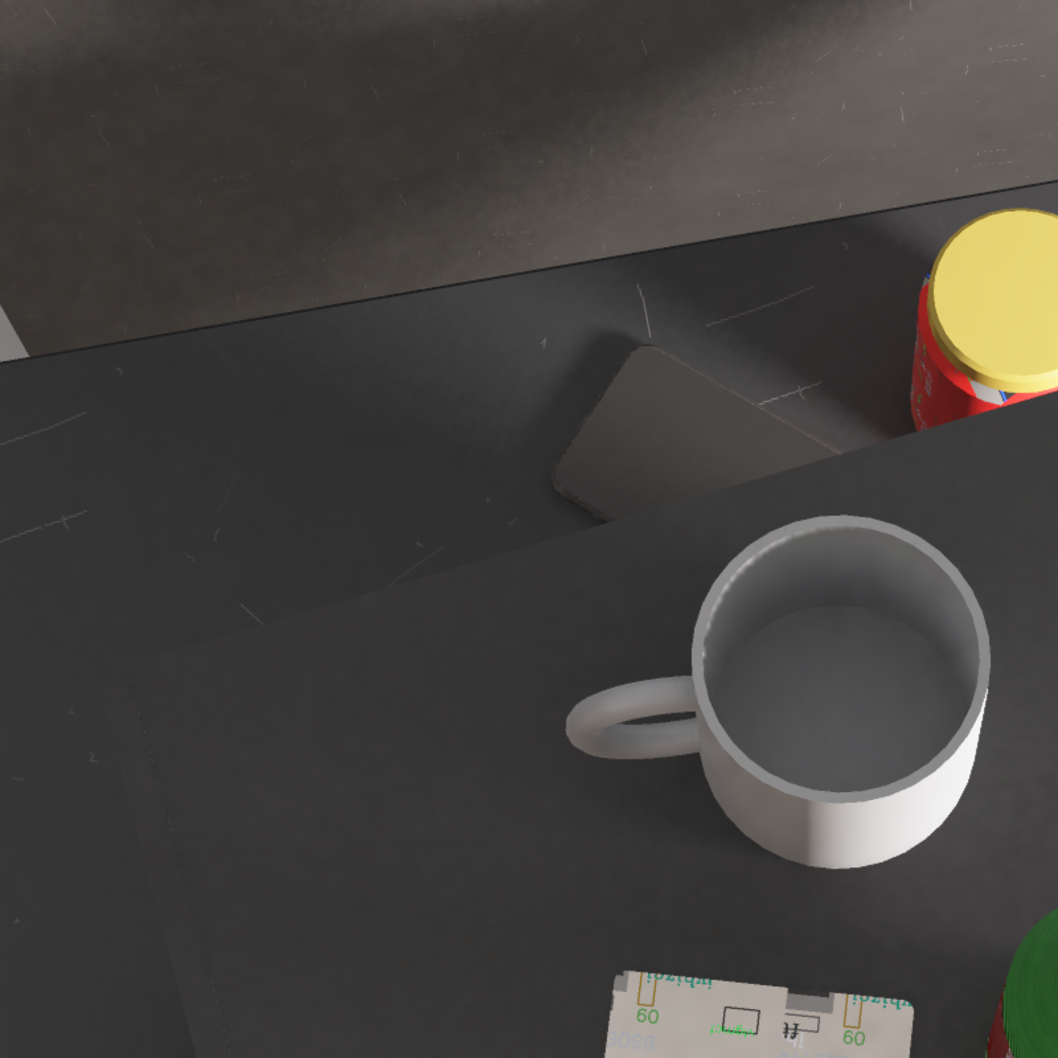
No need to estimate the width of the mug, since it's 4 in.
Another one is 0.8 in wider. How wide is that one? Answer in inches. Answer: 4.8 in
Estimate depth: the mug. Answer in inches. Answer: 49.9 in
